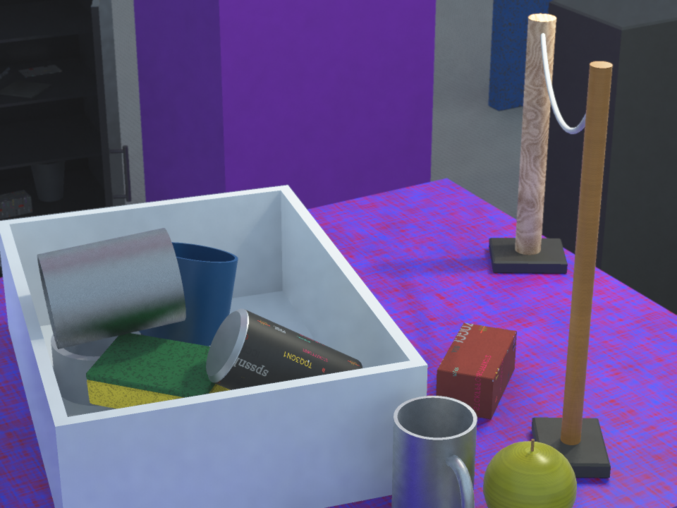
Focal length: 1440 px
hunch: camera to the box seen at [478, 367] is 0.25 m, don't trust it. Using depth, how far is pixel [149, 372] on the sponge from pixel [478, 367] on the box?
My estimate is 0.31 m.
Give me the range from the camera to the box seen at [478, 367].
Close to 1.32 m.
